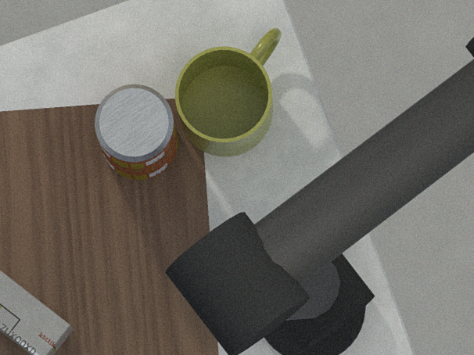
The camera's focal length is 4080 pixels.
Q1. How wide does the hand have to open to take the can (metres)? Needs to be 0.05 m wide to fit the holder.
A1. 0.06 m

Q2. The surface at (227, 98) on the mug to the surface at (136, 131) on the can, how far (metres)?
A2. 0.15 m

